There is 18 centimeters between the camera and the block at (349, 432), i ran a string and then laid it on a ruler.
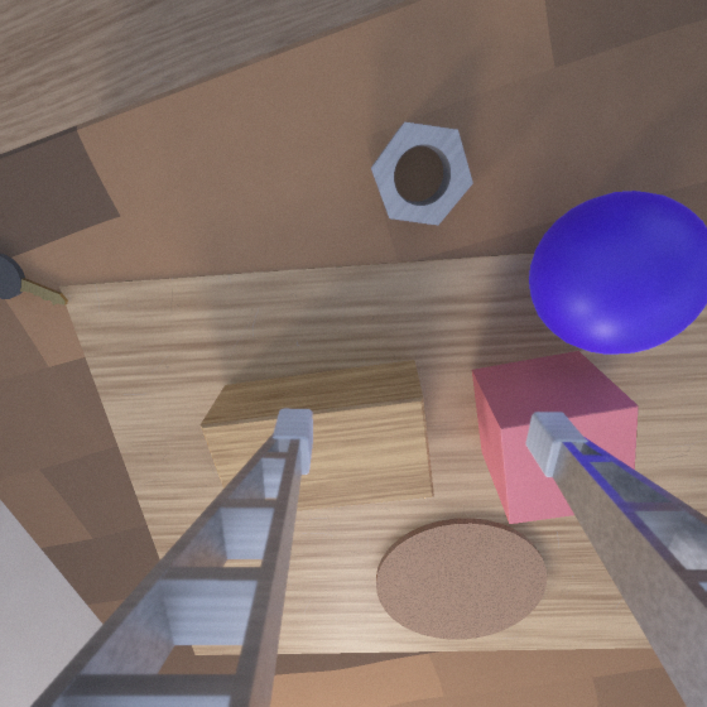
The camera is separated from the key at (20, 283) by 19.3 centimeters.
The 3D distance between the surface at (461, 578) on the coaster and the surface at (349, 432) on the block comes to 14.9 centimeters.
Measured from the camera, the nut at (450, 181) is 15.8 centimeters away.
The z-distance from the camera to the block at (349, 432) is 18 centimeters.
